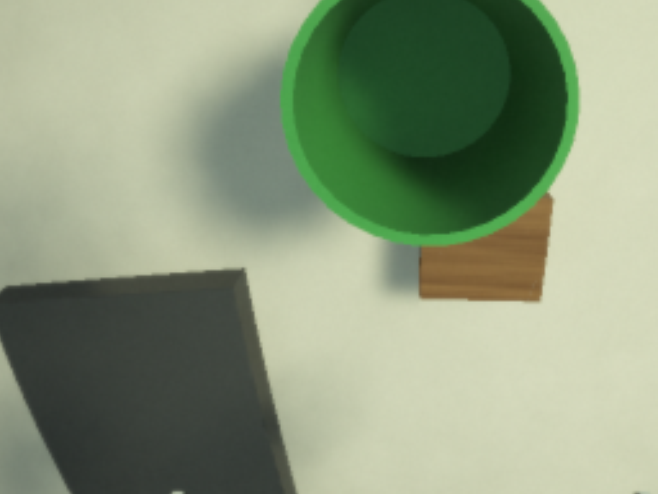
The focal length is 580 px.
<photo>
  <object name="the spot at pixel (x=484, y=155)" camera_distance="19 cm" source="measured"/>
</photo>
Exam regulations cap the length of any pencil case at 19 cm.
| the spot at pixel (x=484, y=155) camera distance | 19 cm |
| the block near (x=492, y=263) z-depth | 21.1 cm |
